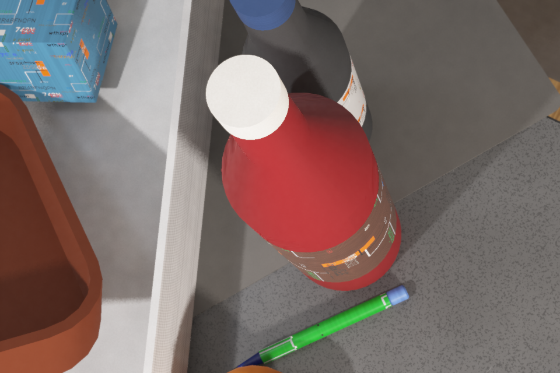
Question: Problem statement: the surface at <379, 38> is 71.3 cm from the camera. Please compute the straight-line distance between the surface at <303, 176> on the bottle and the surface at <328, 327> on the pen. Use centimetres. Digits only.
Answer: 22.5

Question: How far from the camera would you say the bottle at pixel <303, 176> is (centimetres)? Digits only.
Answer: 46.2

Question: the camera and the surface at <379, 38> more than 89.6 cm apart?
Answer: No

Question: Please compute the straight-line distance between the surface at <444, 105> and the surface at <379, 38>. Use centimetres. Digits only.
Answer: 6.7

